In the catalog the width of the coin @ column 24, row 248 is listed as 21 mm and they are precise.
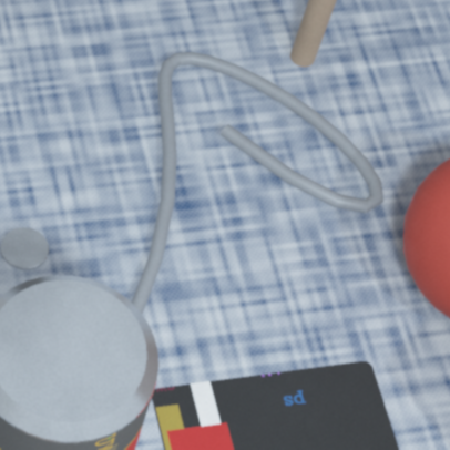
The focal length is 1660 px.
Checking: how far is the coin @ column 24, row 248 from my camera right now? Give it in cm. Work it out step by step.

Real size: about 2.1 cm (as stated)
Edges: (1, 248), (48, 248)
Size in the image = 48 - 1 = 47 px
Depth = focal length * real size / size in the image = 1660 * 2.1 / 47 = 74.2 cm
